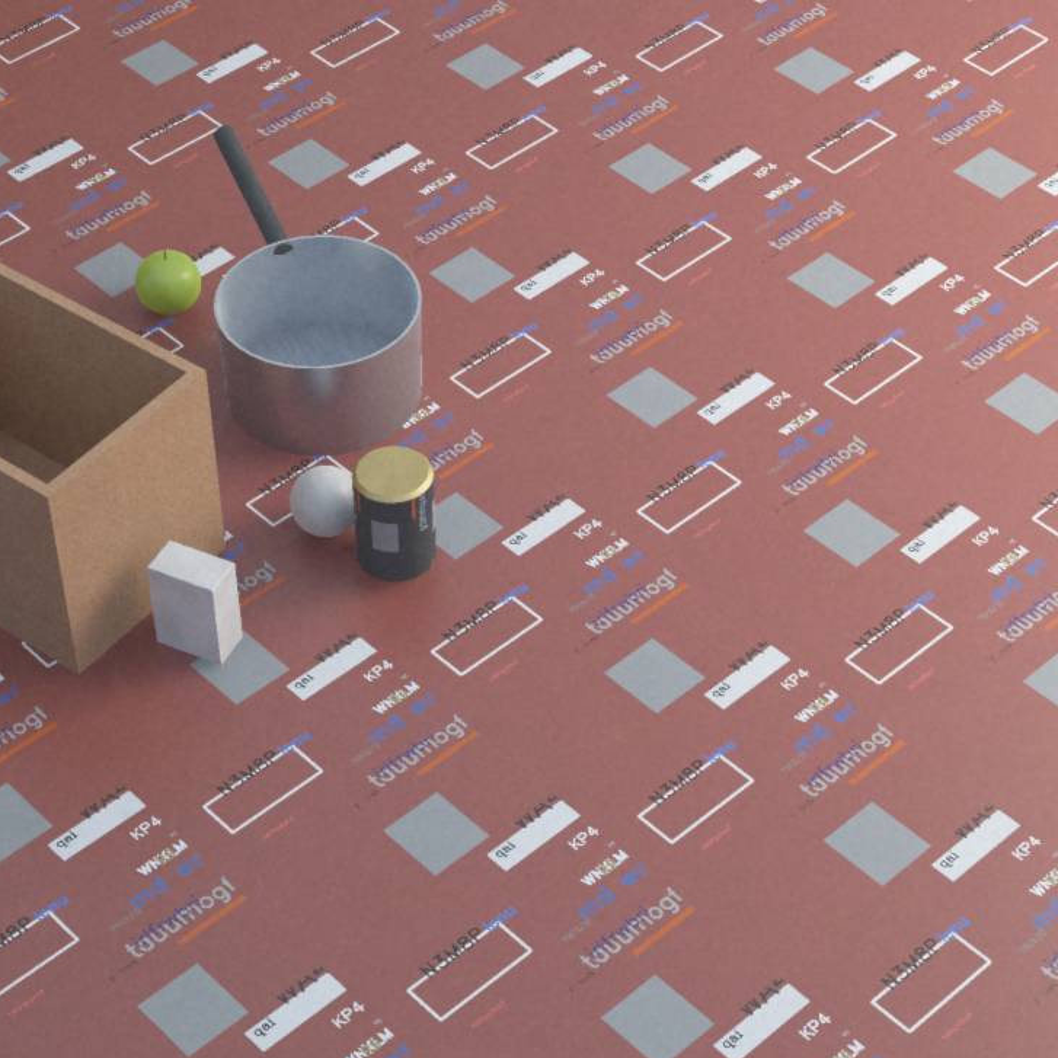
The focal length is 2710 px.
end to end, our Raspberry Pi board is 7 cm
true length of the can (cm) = 12
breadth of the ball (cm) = 6
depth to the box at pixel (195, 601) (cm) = 239
